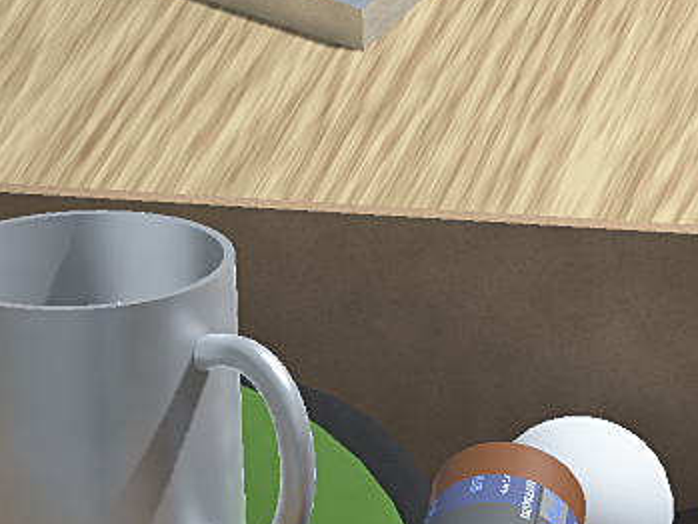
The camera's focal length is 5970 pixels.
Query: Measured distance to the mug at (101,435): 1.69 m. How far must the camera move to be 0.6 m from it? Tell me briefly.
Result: Going by the figure you gave, it's 1.09 m.
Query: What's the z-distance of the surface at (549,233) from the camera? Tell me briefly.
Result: The camera sees the surface at (549,233) at a depth of 1.83 m.
